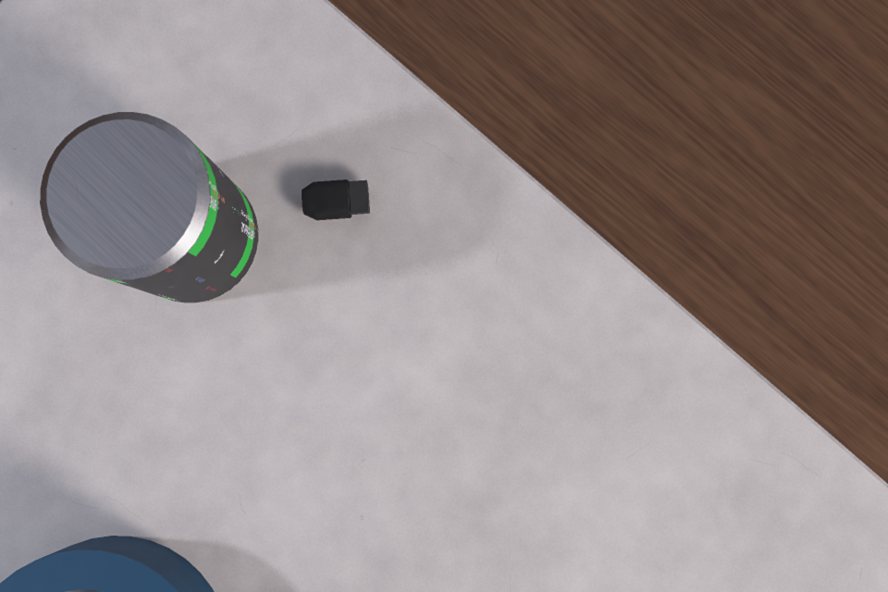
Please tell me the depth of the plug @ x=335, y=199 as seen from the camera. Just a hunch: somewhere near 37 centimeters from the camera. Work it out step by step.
True size ≈ 1.8 cm
Edge pixels: (334, 181), (336, 219)
Size in the image = √((336 − 334)² + (219 − 181)²) = 38 px
Focal length ≈ 1120 px
Distance from the camera = focal length × true size ÷ size in the image = 1120 × 1.8 ÷ 38 = 53.1 cm
